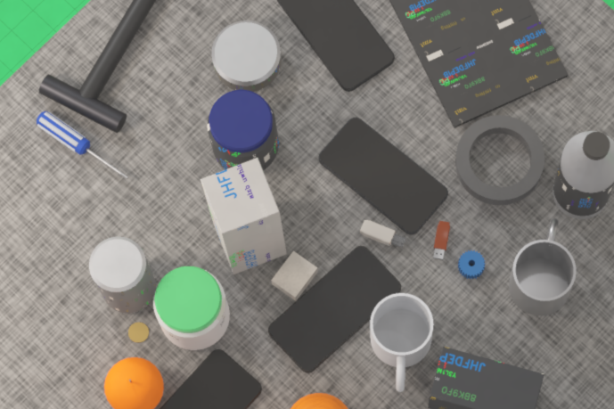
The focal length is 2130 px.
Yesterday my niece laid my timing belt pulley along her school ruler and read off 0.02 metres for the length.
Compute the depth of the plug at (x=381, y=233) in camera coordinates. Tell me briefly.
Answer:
Close to 2.57 metres.
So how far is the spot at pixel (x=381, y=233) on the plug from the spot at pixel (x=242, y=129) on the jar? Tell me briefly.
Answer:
0.21 metres or so.
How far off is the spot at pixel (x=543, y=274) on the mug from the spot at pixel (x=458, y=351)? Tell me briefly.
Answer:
Straight line: 0.17 metres.
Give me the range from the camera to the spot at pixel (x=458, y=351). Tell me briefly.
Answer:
It's 2.47 metres away.
